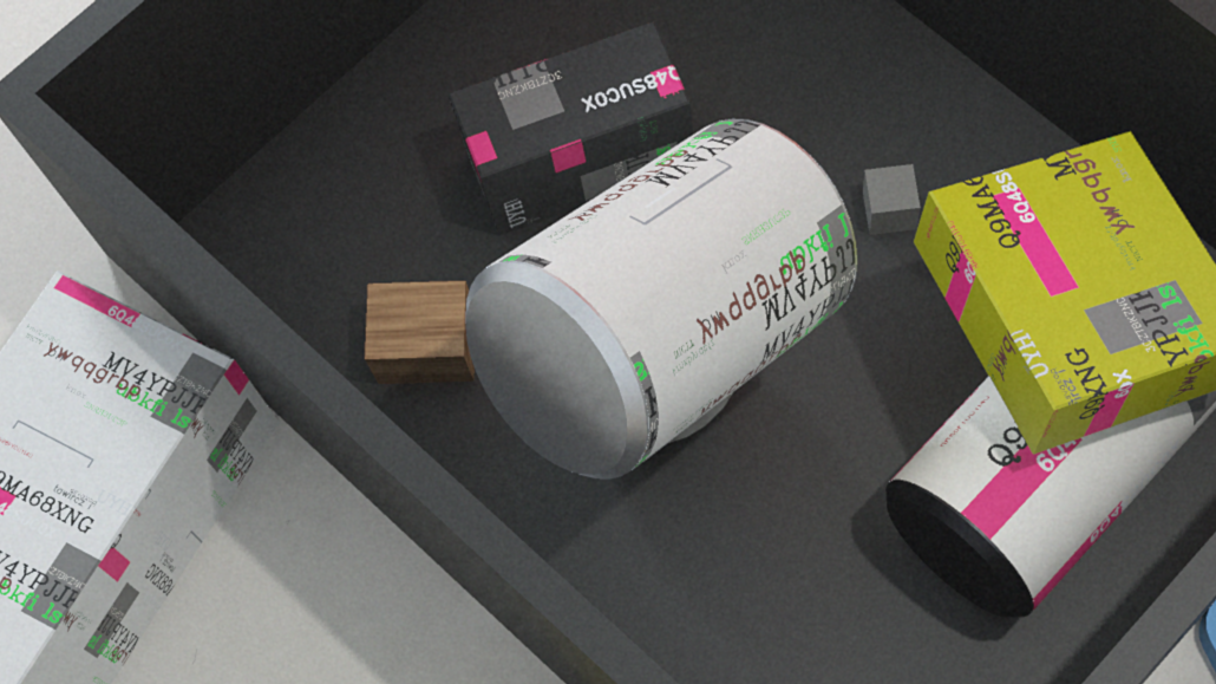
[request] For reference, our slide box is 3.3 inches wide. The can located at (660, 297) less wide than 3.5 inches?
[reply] Yes
